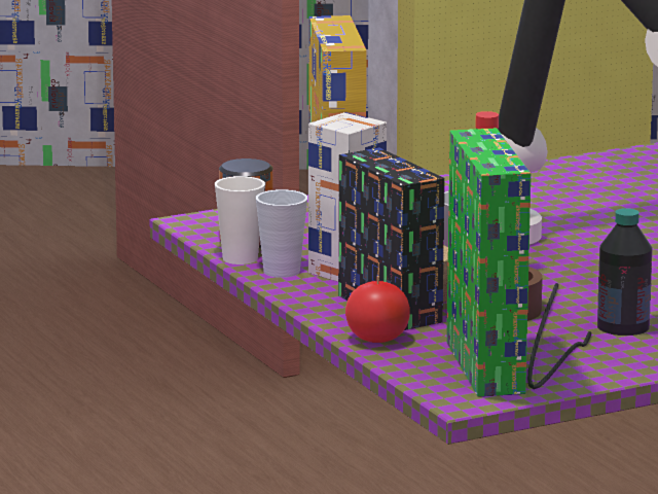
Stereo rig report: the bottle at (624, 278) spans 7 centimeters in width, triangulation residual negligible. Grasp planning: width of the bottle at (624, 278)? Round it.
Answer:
7 centimeters
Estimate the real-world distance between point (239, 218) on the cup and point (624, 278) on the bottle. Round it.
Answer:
60 centimeters
